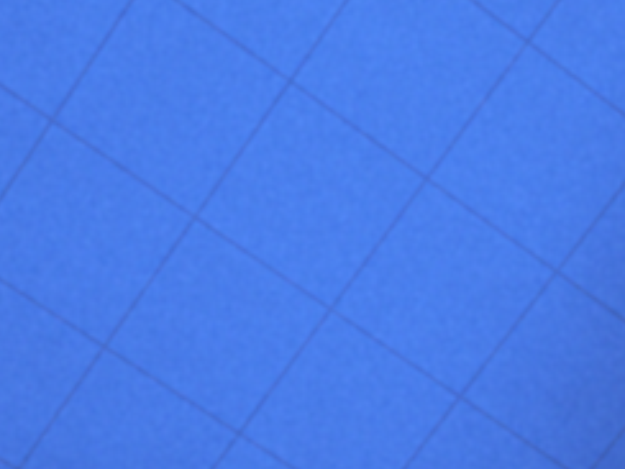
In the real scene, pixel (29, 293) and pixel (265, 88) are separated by 0.099 metres, point to point.
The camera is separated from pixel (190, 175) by 0.341 metres.
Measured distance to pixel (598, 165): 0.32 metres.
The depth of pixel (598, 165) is 0.32 metres.
